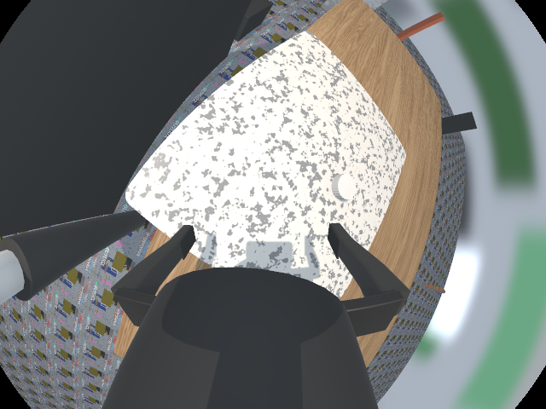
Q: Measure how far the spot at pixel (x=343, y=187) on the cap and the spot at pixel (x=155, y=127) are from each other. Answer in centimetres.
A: 87.6
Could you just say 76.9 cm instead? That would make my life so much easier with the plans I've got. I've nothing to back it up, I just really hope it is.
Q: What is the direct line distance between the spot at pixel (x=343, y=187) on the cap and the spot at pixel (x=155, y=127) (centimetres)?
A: 87.6
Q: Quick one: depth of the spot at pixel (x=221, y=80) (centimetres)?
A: 97.2
